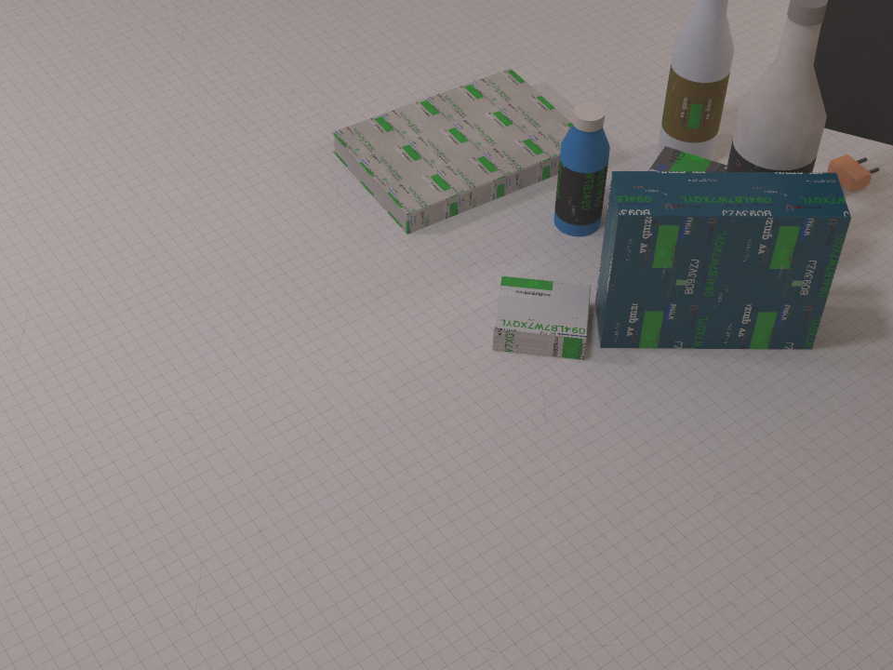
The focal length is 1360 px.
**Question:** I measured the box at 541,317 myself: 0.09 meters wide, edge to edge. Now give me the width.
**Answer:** 0.09 meters

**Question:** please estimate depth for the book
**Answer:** roughly 1.54 meters

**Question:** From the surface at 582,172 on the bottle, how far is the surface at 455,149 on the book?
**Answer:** roughly 0.18 meters

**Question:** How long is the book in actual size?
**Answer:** roughly 0.25 meters

